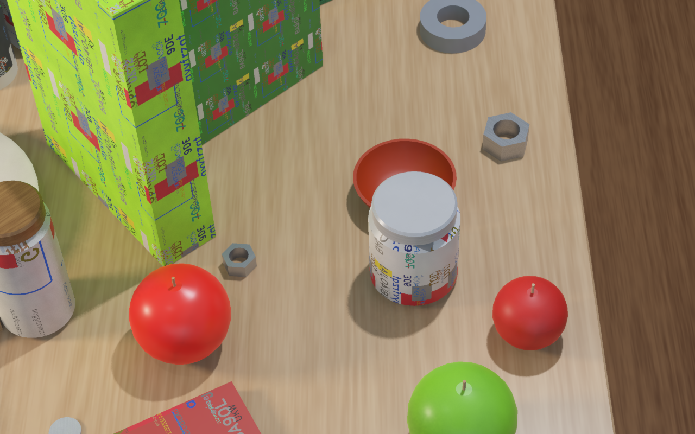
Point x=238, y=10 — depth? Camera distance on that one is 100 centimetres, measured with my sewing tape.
100 centimetres

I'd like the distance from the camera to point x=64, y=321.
95 centimetres

